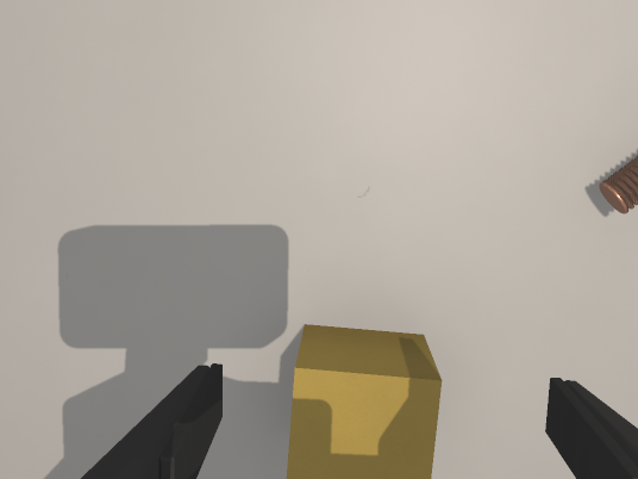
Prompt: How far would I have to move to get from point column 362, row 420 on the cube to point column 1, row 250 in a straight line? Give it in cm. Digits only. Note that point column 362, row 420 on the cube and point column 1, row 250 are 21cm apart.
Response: 21

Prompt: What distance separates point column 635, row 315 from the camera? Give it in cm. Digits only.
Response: 33

